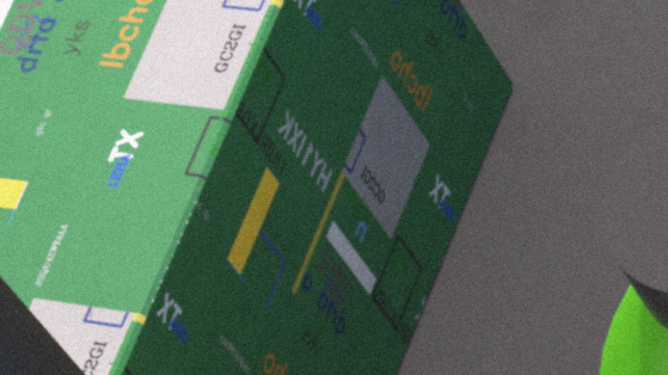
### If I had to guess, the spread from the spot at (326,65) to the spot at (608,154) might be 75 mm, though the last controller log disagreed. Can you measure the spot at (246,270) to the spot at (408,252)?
52 mm

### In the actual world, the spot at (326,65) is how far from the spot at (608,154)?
64 mm

